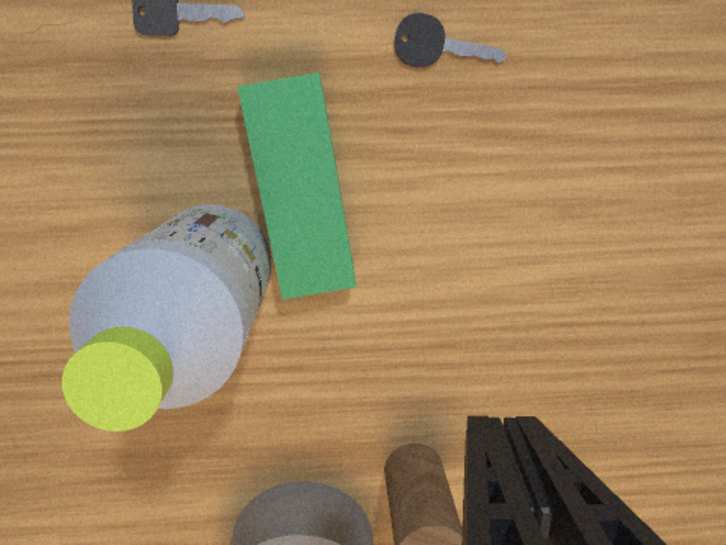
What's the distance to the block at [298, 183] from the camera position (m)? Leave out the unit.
0.288
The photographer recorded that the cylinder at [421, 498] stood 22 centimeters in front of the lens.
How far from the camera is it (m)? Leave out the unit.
0.22
